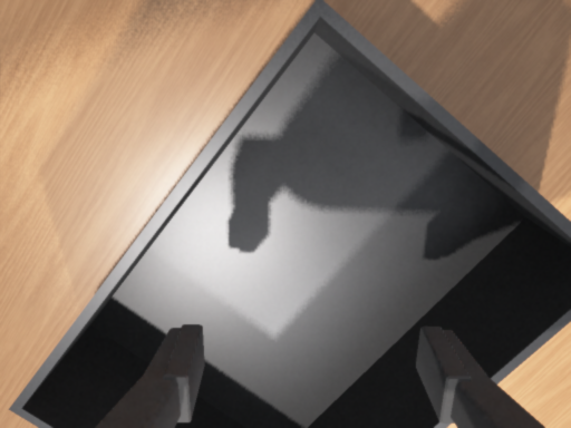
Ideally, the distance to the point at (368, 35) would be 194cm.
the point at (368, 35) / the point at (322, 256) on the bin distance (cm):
9
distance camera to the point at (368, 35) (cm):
16
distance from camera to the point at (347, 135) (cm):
17
